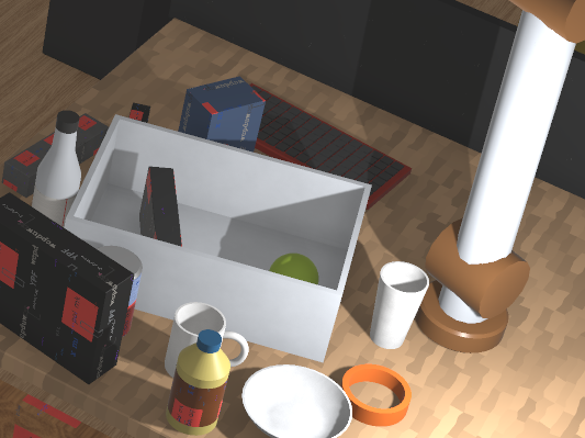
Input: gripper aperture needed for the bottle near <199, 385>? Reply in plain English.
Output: roughly 0.07 meters
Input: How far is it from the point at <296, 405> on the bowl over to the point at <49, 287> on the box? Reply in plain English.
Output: It comes to 0.36 meters.
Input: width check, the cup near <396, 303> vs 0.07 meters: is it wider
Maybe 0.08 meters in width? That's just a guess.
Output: no
